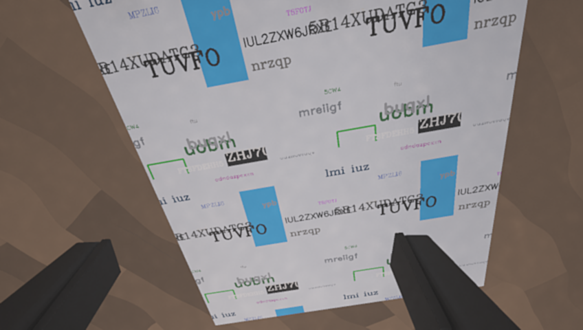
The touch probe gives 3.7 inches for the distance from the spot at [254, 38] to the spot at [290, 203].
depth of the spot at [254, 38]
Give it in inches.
5.9 inches
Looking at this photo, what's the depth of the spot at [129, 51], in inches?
5.9 inches
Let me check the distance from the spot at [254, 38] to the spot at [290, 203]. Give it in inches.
3.7 inches
